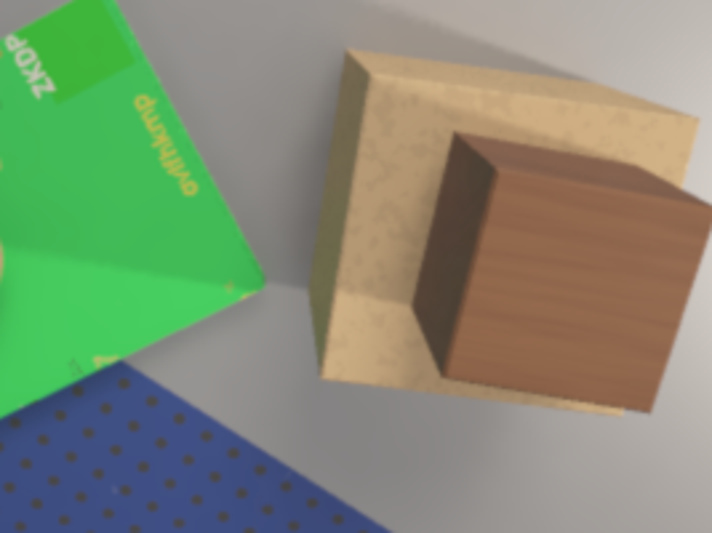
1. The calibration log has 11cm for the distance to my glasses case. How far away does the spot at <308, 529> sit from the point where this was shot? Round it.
The spot at <308, 529> is at a depth of 41cm.
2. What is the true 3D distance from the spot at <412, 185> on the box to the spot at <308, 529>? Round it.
Taking depth into account, the spot at <412, 185> on the box and the spot at <308, 529> are 19cm apart.
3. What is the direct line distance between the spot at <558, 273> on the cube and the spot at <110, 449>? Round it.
Measured in 3D, the distance from the spot at <558, 273> on the cube to the spot at <110, 449> is 23cm.
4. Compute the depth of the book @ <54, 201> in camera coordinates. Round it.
Seen from the camera, the book @ <54, 201> lies at a depth of 34cm.
